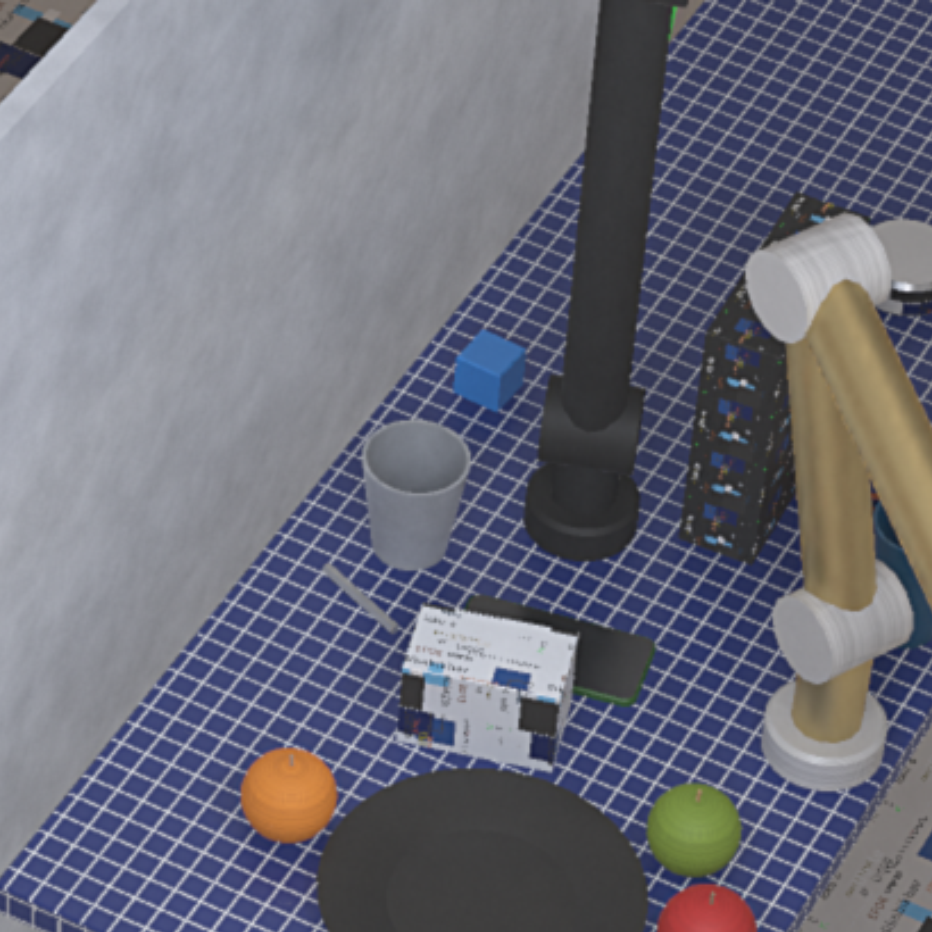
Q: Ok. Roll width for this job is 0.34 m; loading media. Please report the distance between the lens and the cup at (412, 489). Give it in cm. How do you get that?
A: Physical size ≈ 11.1 cm
Endpoints: (415, 421), (415, 569)
Size in pixels = 569 − 421 = 148 px
Focal length ≈ 5560 px
Depth = focal length × physical size / size in pixels = 5560 × 11.1 / 148 = 417.0 cm
